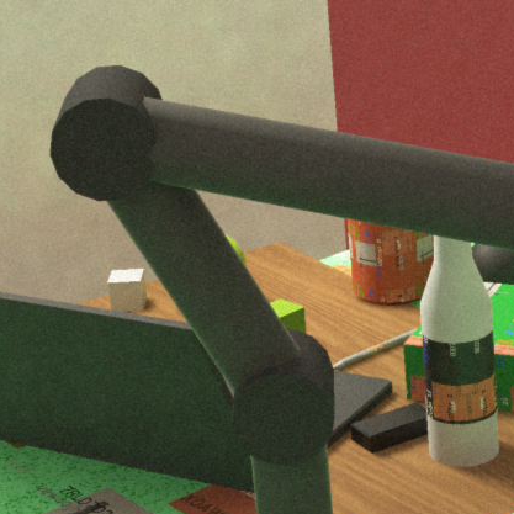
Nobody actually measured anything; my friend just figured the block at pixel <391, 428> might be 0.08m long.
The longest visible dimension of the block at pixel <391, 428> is 0.07m.
